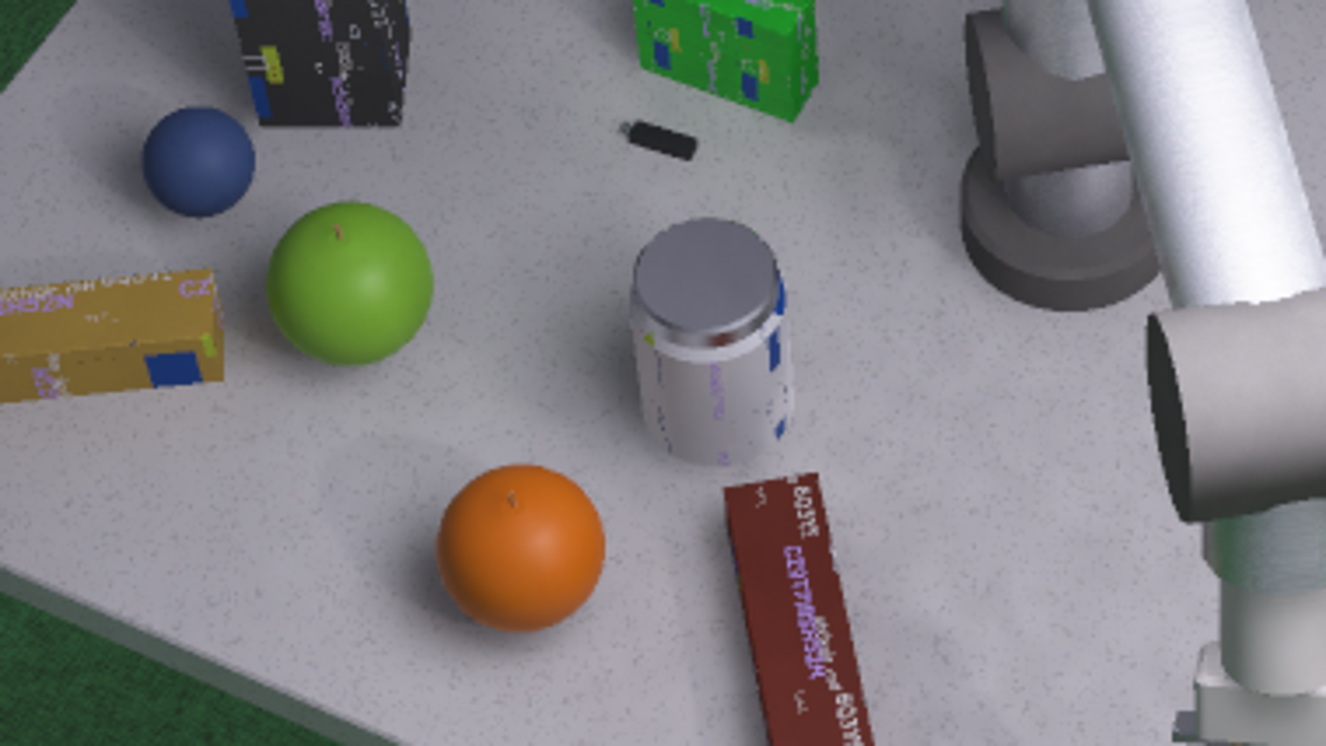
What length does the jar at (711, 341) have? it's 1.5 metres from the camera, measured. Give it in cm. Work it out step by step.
Distance: about 150.0 cm (given)
Opposite edges: (701, 218), (721, 462)
Apparent size = sqrt((721 - 701)^2 + (462 - 218)^2) = 245 px
Focal length: about 3960 px
True size = distance * apparent size / focal length = 150.0 * 245 / 3960 = 9.3 cm
